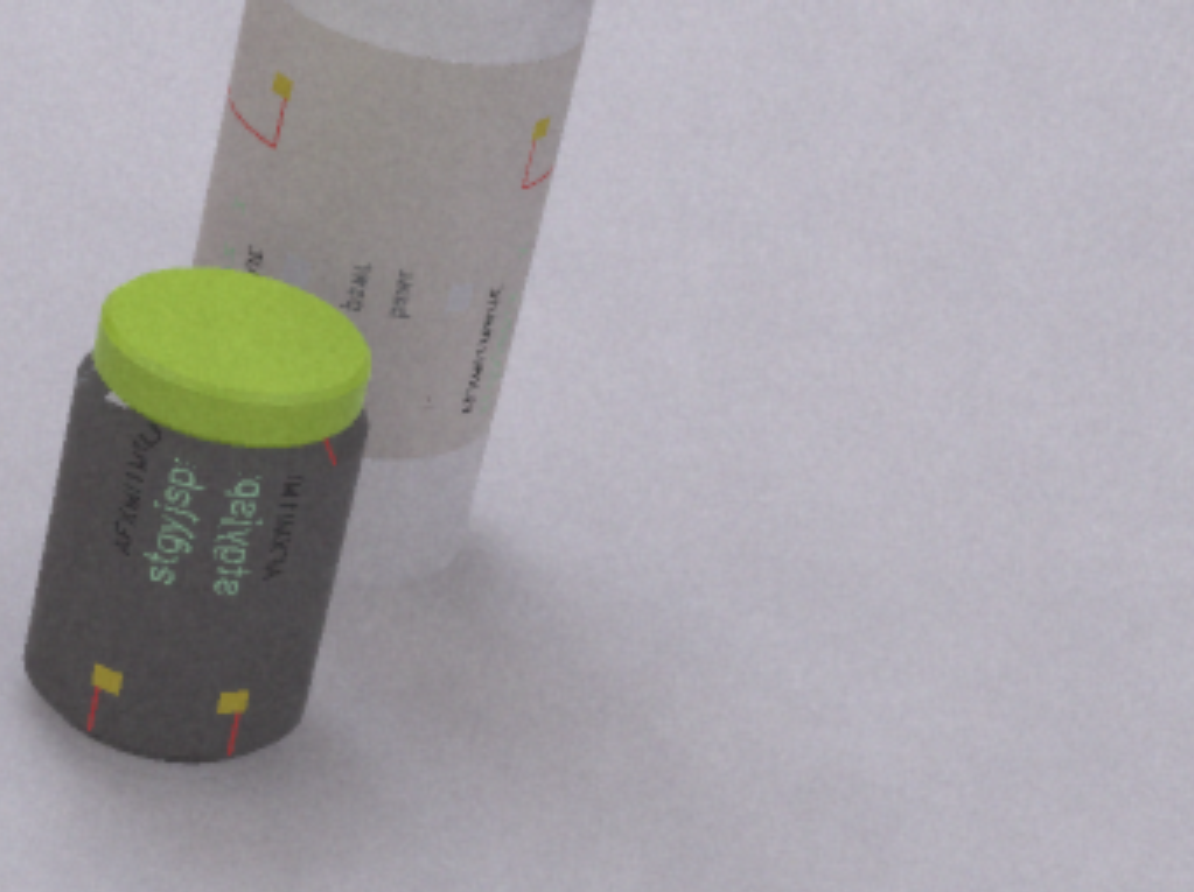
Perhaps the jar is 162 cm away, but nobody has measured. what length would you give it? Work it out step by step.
Distance ≈ 120.9 cm
Edge pixels: (151, 755), (248, 275)
Apparent span = √((248 − 151)² + (755 − 275)²) = 490 px
Focal length ≈ 4900 px
Physical span = distance × apparent span / focal length = 120.9 × 490 / 4900 = 12.1 cm
